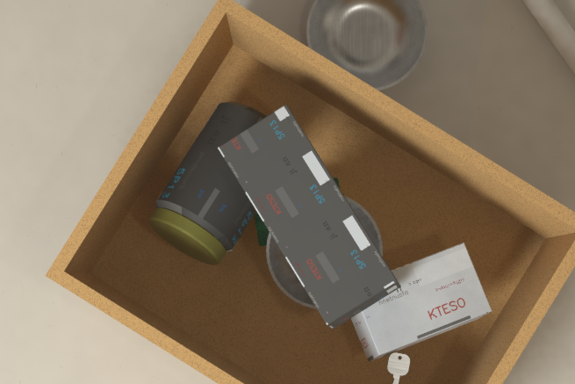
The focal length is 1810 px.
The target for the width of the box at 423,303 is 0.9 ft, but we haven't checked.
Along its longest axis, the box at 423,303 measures 0.4 ft.
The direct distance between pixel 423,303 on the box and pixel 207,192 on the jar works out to 0.8 ft.
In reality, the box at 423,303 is 0.2 ft wide.
